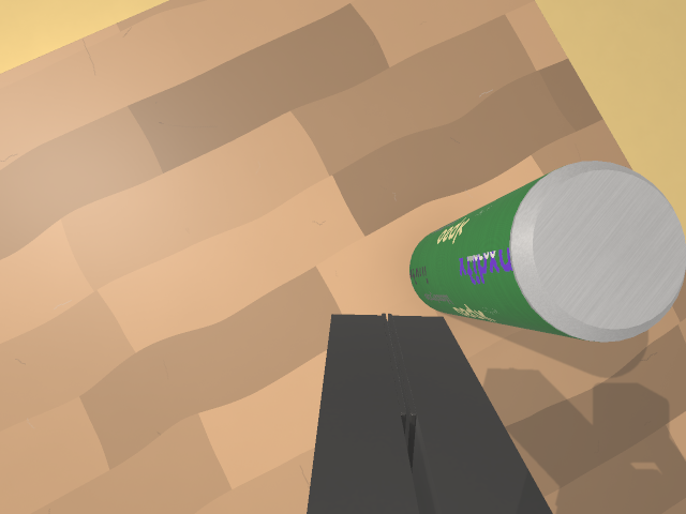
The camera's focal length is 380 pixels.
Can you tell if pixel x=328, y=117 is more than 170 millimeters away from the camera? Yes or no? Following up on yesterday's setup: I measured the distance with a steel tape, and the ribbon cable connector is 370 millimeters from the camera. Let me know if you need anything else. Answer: Yes
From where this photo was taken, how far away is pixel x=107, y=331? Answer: Maybe 225 millimeters.
